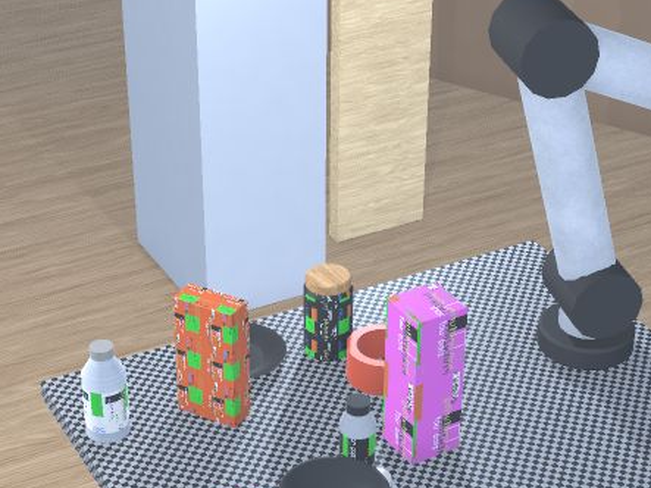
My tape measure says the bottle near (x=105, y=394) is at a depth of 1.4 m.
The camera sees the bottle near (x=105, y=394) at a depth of 1.4 m.
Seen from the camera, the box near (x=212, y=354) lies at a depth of 1.4 m.
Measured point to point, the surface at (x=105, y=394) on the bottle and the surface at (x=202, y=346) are 0.1 m apart.
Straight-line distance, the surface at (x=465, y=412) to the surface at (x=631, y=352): 0.2 m.
